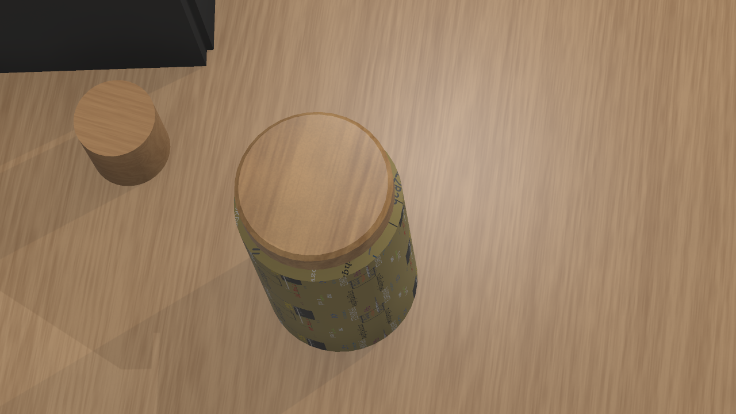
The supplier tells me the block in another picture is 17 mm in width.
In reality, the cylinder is 39 mm wide.
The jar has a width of 69 mm.
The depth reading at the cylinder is 883 mm.
